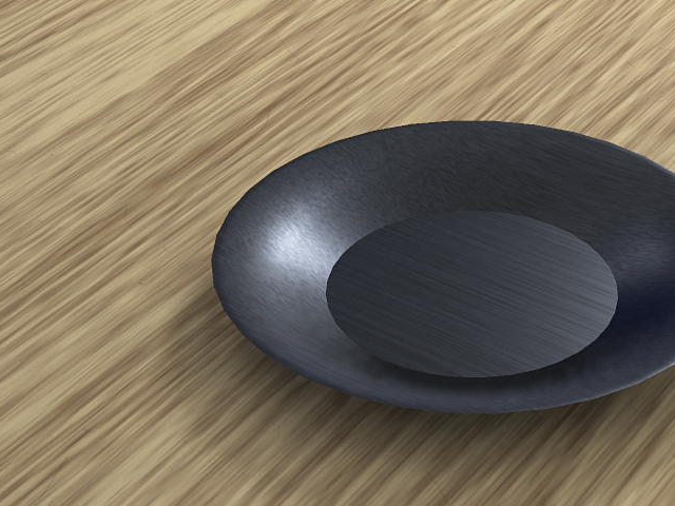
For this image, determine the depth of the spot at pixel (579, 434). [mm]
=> 564 mm
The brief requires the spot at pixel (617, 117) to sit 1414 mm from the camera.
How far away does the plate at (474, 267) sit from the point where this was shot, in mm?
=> 634 mm
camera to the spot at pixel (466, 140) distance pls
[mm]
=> 680 mm
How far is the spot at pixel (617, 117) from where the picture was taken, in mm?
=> 724 mm
